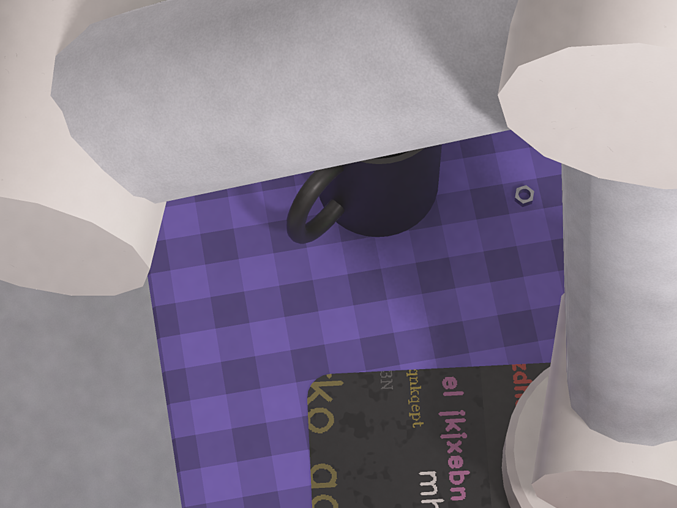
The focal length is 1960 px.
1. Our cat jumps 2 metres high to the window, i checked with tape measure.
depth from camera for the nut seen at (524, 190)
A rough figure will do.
Somewhere near 1.07 metres.
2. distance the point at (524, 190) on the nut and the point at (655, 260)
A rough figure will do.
The distance is about 0.4 metres.
